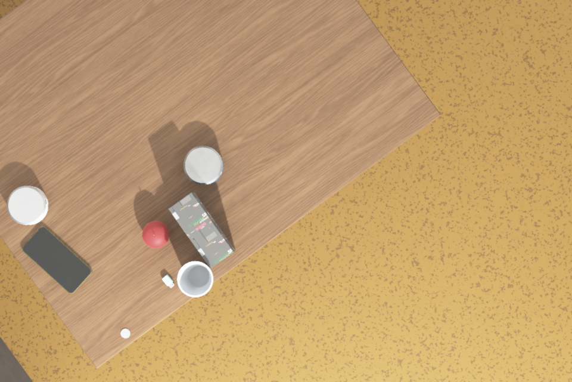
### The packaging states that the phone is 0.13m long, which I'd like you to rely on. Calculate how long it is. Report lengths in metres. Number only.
0.13

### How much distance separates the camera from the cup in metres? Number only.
2.26

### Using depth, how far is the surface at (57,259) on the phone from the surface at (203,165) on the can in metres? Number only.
0.33

